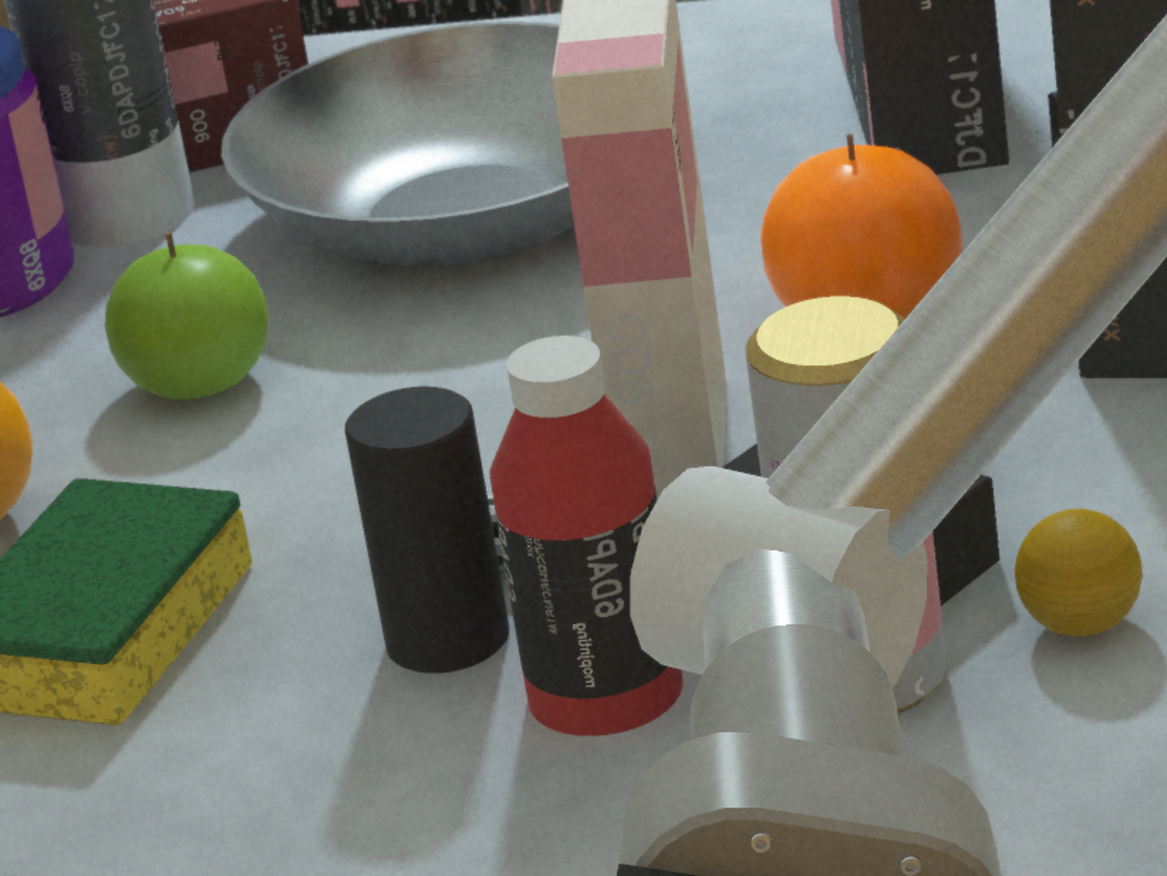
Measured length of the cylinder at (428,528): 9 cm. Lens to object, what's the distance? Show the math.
True span = 9.0 cm (as stated)
Opposite edges: (402, 388), (452, 671)
Apparent span = √((452 − 402)² + (671 − 388)²) = 287 px
Focal length ≈ 3770 px
Distance from the camera = focal length × true span / apparent span = 3770 × 9.0 / 287 = 118.2 cm
